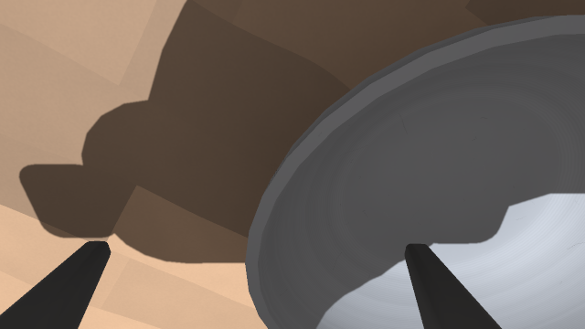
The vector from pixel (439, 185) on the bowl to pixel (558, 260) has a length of 0.05 m.
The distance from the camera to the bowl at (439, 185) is 0.12 m.
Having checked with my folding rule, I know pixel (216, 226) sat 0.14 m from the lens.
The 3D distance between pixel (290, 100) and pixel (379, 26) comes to 0.03 m.
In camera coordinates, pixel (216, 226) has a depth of 0.14 m.
